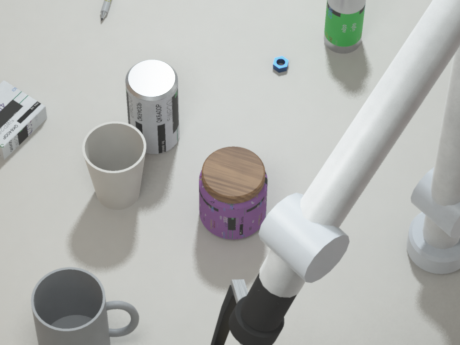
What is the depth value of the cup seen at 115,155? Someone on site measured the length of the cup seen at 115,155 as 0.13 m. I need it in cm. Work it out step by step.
Real size = 13.0 cm (as stated)
Edges: (105, 206), (117, 122)
Size in the image = √((117 − 105)² + (206 − 122)²) = 85 px
Focal length ≈ 1630 px
Depth = focal length × real size ÷ size in the image = 1630 × 13.0 ÷ 85 = 249.3 cm
